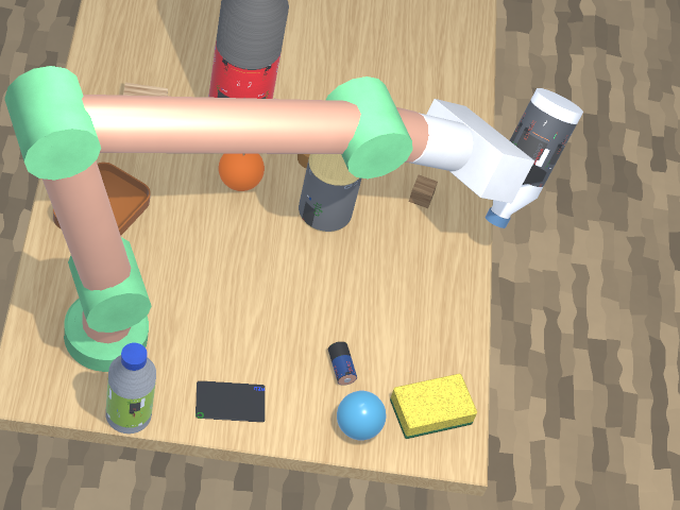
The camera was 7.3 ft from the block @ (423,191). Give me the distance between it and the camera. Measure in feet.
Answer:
7.3 ft
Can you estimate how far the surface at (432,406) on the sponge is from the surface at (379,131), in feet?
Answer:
roughly 1.3 ft
